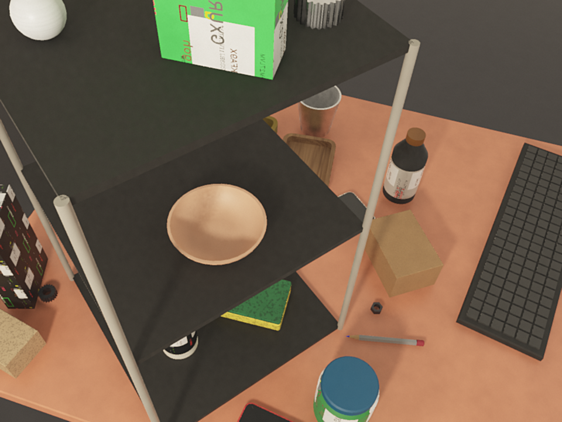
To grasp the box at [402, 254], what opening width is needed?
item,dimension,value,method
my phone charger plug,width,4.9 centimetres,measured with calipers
about 9.6 centimetres
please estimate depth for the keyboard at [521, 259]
about 92.9 centimetres
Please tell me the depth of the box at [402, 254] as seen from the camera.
about 87.6 centimetres
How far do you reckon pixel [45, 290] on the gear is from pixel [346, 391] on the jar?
about 48.5 centimetres
